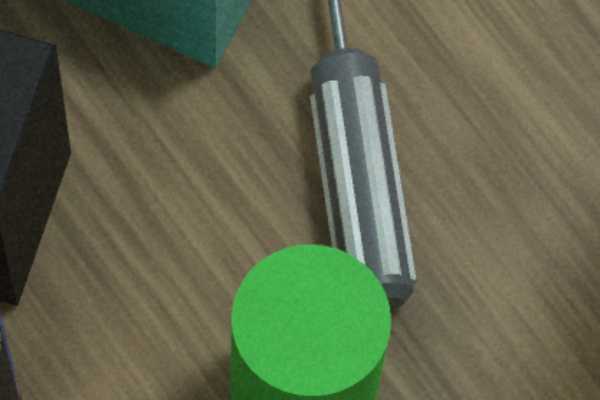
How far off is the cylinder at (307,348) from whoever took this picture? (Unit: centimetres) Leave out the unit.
59.7
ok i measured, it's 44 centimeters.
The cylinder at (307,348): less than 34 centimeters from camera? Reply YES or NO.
NO
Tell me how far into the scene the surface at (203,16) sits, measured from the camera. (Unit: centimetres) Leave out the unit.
48.2
